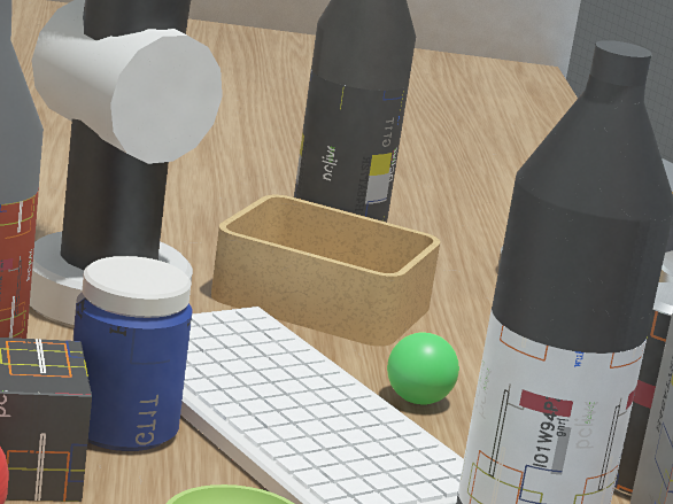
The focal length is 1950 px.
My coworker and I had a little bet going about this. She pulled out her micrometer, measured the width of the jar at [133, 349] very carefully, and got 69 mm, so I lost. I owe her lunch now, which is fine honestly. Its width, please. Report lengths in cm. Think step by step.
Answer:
Real size ≈ 6.9 cm, as given
There's nothing to calculate: the width is 6.9 cm.
